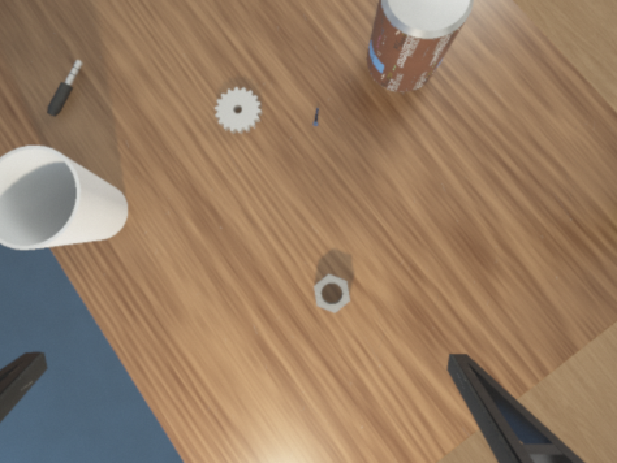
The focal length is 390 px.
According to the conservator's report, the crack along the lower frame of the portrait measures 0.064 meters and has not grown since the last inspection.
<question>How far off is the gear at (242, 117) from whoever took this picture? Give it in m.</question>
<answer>0.406 meters</answer>
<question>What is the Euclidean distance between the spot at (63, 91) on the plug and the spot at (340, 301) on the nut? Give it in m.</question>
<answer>0.368 meters</answer>
